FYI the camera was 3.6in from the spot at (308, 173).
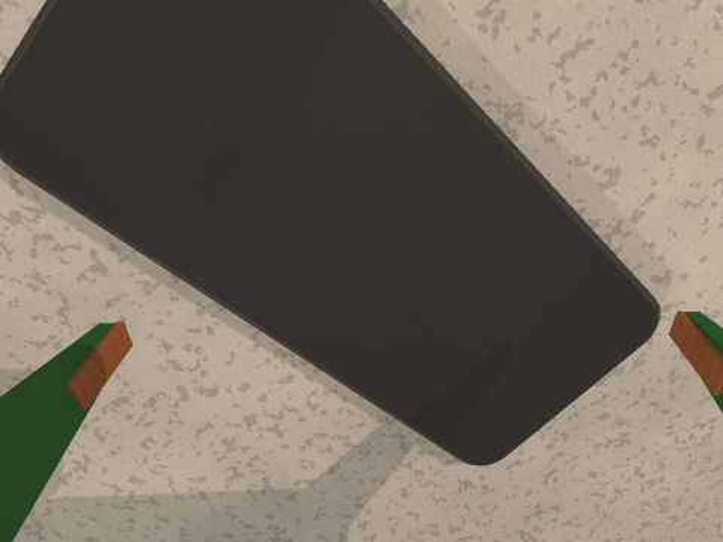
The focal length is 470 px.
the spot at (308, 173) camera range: 3.6in.
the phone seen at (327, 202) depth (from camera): 3.7in.
